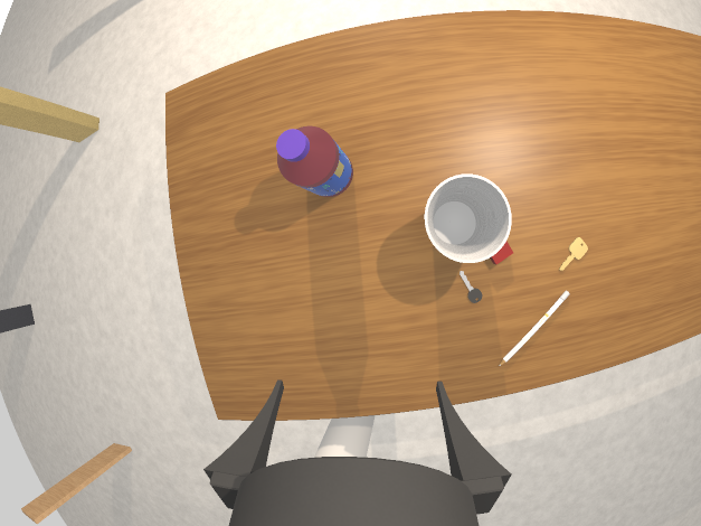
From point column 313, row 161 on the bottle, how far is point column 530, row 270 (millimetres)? Approx. 318 mm
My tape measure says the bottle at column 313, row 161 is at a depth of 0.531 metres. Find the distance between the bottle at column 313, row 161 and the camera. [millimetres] 531 mm
